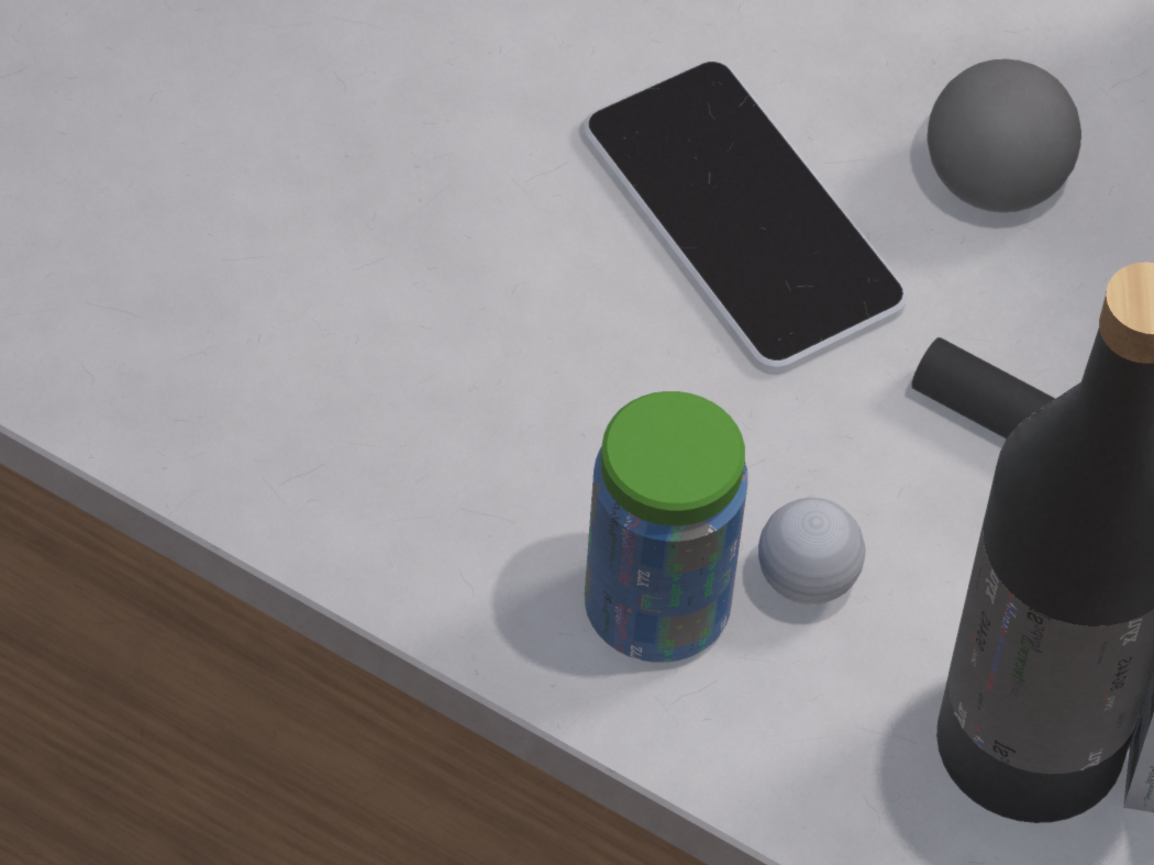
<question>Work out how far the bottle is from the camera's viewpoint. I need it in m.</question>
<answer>1.39 metres</answer>
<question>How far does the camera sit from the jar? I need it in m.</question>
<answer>1.5 metres</answer>
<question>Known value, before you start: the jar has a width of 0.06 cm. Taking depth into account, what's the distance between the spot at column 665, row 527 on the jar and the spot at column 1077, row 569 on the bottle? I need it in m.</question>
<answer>0.18 metres</answer>
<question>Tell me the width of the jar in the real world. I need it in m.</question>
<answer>Roughly 0.06 metres. The 0.06 cm figure must have the wrong number or unit.</answer>
